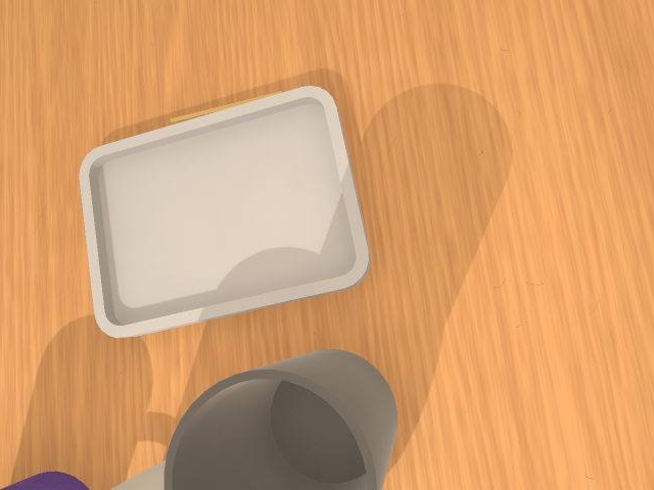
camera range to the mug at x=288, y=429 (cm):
26
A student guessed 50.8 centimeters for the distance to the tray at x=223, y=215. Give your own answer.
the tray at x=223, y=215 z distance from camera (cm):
28.6
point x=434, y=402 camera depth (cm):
25.1
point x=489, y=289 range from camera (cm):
25.3
